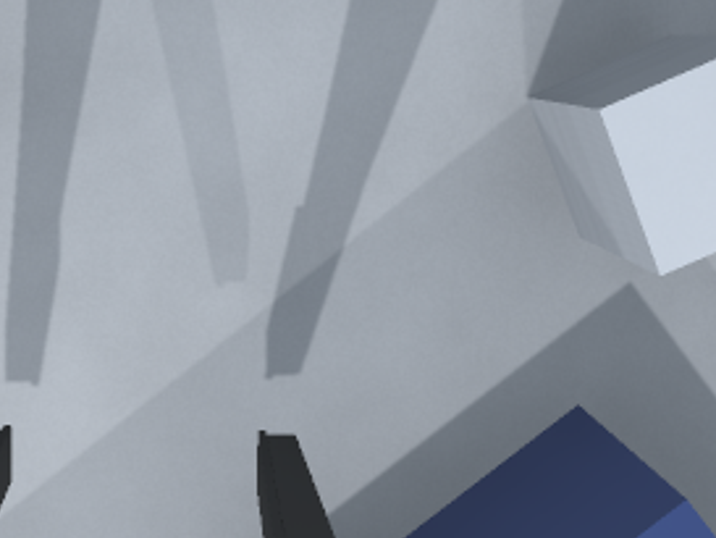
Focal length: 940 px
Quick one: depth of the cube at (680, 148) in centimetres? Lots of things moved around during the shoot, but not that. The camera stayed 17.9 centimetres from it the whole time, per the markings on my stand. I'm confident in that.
17.9
